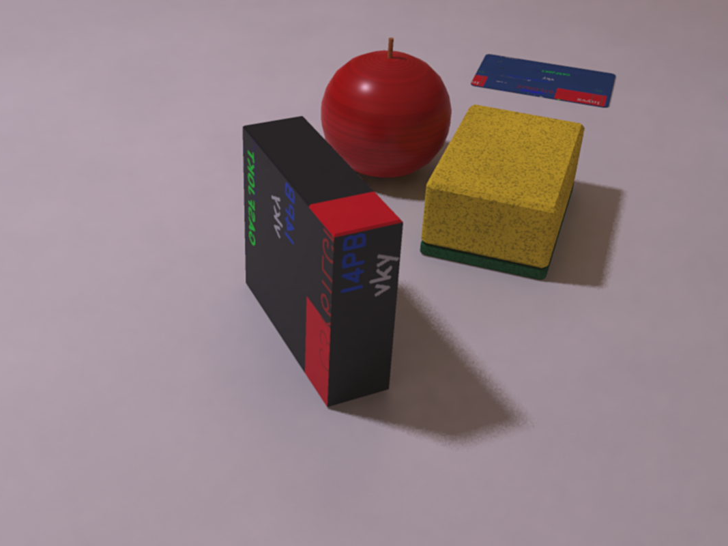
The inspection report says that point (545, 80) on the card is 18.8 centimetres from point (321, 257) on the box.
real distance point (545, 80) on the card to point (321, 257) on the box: 18.8 centimetres
